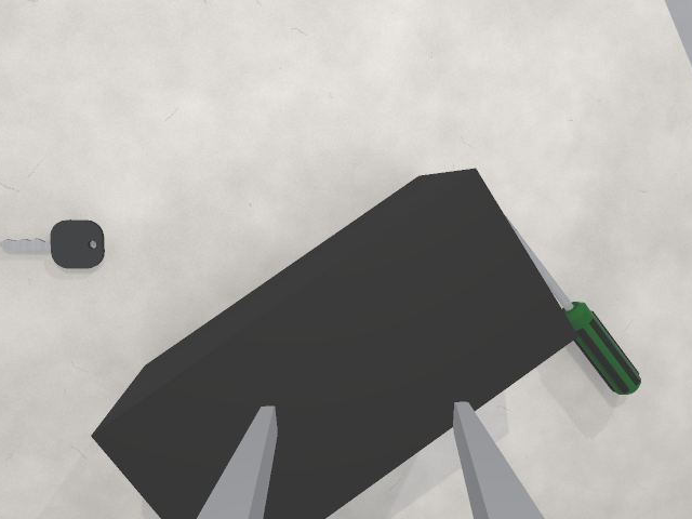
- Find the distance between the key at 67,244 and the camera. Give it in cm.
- ~26.5 cm
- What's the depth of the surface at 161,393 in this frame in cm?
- ~19.8 cm
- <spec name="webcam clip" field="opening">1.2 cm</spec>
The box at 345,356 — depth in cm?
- ~20.6 cm
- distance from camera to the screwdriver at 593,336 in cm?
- ~29.3 cm
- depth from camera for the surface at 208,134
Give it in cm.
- ~27 cm
